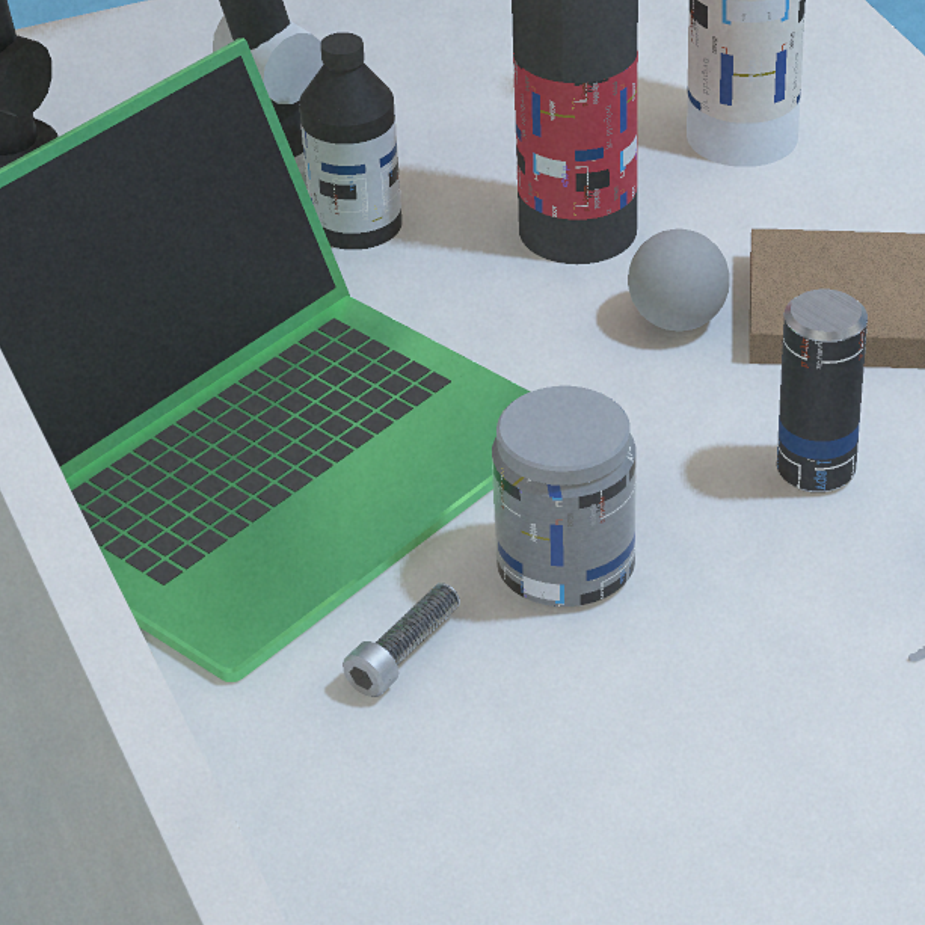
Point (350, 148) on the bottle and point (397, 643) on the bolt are 1.5 feet apart.
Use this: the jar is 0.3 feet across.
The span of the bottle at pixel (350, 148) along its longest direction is 0.6 feet.
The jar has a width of 0.3 feet.
